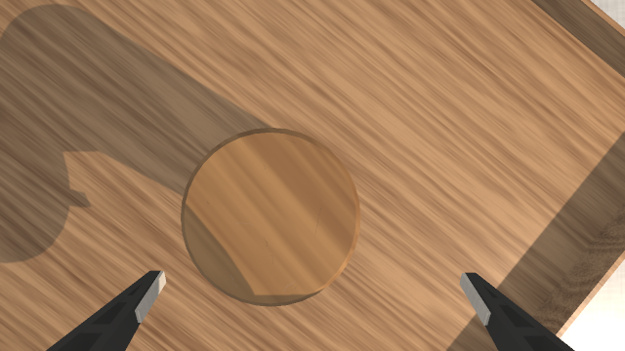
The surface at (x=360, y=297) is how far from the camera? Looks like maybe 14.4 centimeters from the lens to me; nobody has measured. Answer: Somewhere near 15.3 centimeters.
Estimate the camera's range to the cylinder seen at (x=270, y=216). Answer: The depth is 8.3 centimeters.
